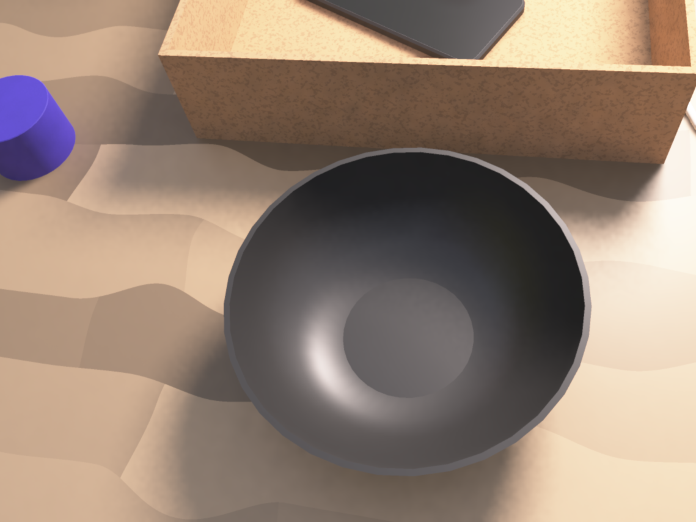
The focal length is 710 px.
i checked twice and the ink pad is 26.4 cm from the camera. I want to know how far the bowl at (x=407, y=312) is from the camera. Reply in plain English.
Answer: Estimated at 39.4 cm.
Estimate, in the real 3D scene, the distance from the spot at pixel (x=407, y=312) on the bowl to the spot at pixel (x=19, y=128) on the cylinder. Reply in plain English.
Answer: Approximately 27.2 cm.
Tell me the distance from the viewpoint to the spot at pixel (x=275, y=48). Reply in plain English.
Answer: 51.4 cm from the camera.
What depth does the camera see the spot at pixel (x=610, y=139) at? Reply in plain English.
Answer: About 41.7 cm.
